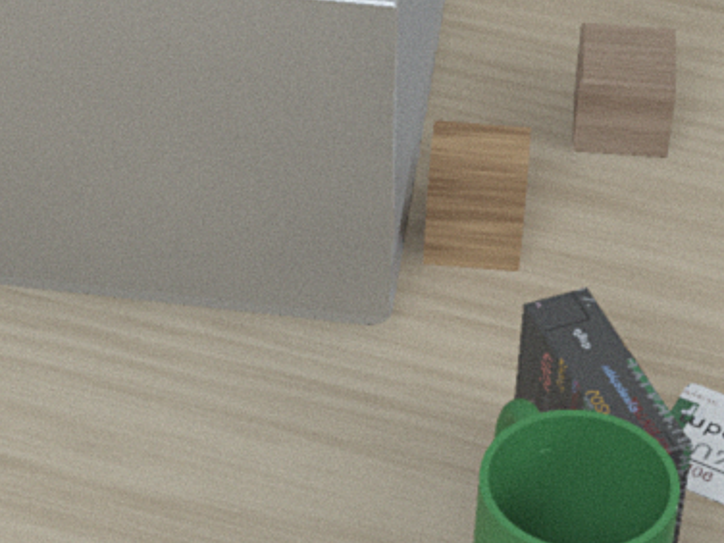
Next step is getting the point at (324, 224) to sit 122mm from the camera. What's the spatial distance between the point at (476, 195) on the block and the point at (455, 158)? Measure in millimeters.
17
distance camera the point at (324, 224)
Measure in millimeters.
1221
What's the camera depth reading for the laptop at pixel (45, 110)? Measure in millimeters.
1181
